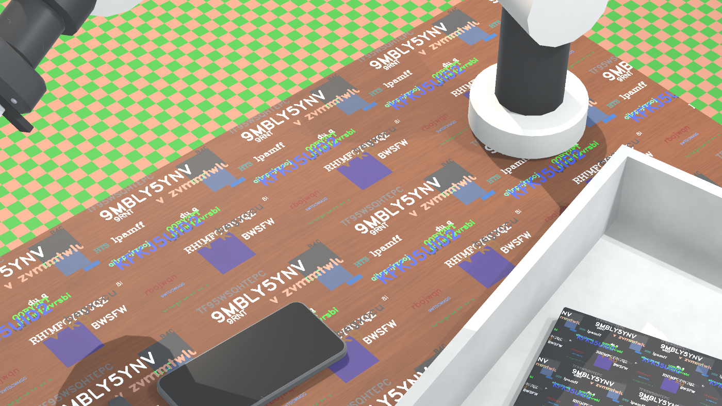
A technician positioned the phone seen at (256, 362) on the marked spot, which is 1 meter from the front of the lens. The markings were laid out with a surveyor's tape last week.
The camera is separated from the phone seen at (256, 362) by 1 meter.
